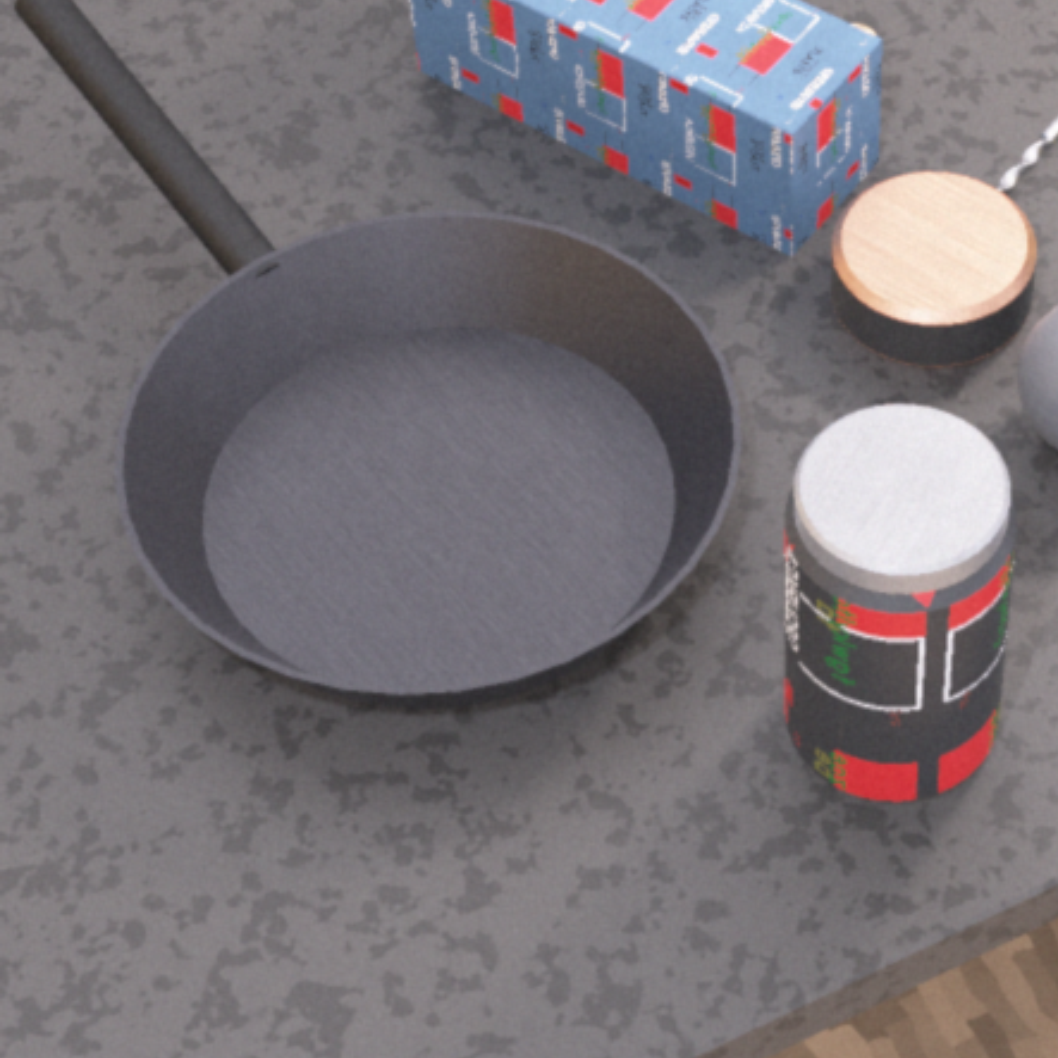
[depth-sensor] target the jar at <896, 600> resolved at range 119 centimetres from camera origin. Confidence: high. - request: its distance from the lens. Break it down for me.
Distance ≈ 119.0 cm, as given
There's nothing to calculate: the depth is 119.0 cm.
